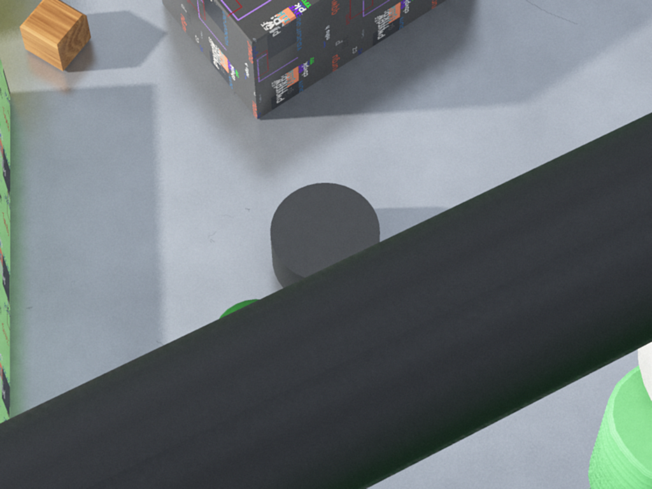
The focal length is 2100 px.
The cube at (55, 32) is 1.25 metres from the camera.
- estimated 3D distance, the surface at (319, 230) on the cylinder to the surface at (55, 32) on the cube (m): 0.21
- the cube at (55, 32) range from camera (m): 1.25
